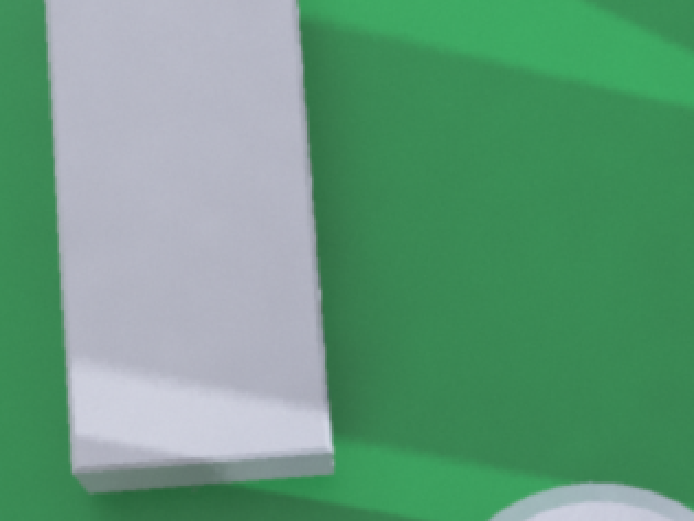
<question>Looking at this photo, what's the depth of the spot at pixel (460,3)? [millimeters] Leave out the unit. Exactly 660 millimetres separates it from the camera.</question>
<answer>660</answer>
